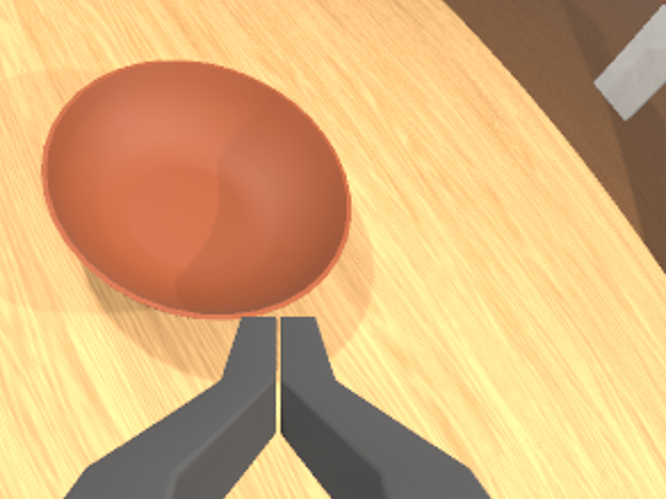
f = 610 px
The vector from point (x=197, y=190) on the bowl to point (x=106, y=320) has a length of 11 cm.
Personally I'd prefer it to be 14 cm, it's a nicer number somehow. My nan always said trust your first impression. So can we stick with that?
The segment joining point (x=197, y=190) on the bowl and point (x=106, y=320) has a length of 11 cm.
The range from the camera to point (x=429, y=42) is 60 cm.
